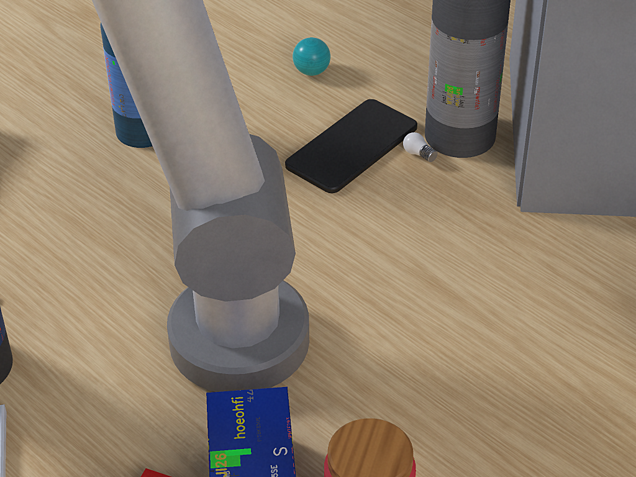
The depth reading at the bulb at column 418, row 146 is 54.8 inches.
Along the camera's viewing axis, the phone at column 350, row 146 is 55.4 inches out.
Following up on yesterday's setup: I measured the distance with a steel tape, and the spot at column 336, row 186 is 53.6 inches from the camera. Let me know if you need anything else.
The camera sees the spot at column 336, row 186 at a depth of 53.6 inches.
